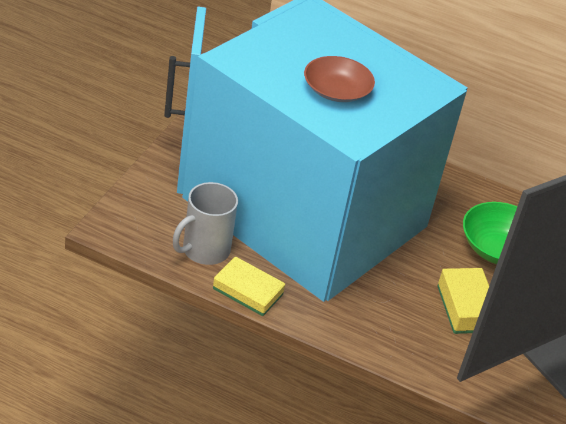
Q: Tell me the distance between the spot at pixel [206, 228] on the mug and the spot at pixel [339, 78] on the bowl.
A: around 0.31 m
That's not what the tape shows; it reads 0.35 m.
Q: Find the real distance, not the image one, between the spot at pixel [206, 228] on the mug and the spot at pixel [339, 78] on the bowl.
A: 0.35 m
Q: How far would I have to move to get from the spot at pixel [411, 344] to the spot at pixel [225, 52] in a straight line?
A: around 0.6 m
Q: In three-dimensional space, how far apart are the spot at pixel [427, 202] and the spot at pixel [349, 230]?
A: around 0.27 m
